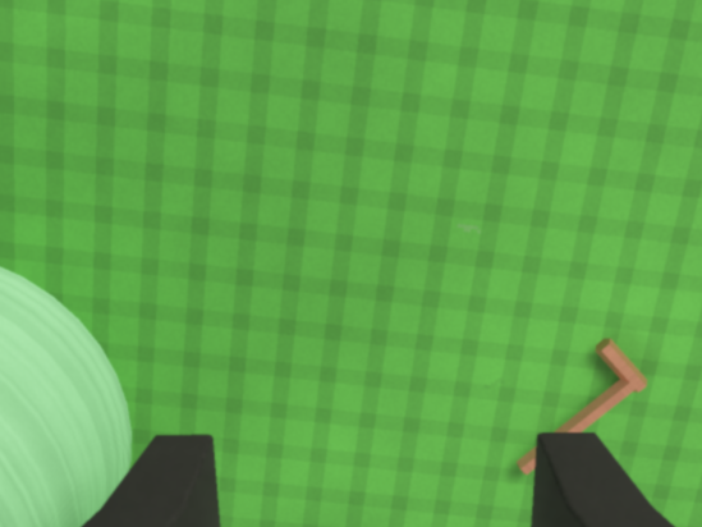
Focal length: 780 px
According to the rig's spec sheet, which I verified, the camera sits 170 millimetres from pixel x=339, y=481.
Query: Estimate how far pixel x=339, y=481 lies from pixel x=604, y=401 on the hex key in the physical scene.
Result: 59 millimetres
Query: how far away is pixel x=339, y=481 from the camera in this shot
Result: 170 millimetres
